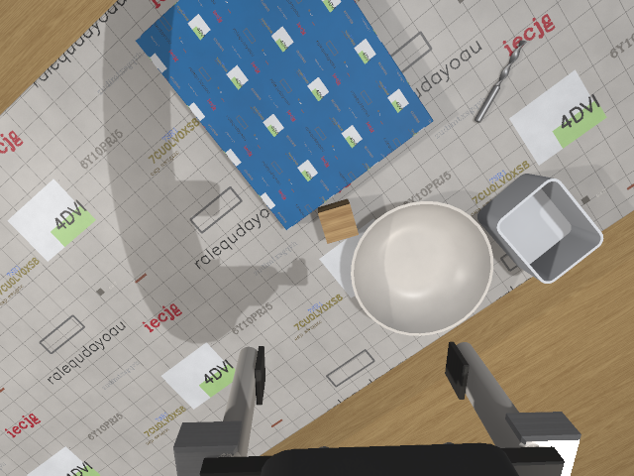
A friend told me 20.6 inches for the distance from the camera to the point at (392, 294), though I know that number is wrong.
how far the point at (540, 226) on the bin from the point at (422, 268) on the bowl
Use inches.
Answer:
5.4
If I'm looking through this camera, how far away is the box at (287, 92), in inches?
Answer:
15
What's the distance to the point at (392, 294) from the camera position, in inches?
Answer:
17.9
